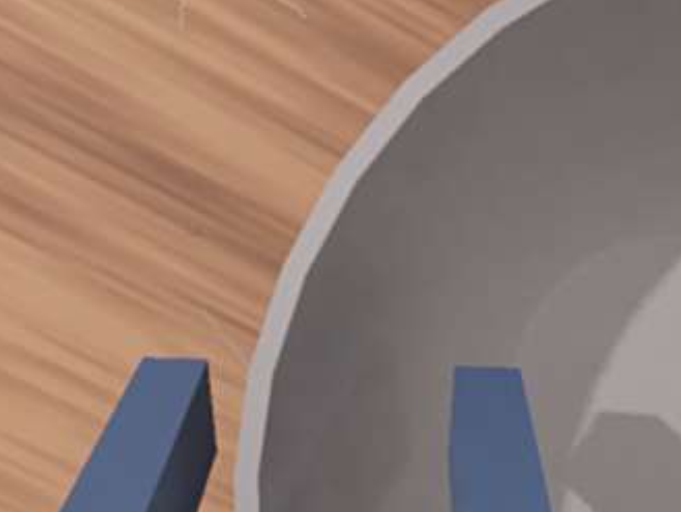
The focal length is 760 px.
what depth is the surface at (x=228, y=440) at 15.4 centimeters.
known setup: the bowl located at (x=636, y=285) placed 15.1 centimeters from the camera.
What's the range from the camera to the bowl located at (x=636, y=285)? 15.1 centimeters.
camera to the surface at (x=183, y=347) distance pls 15.6 centimeters.
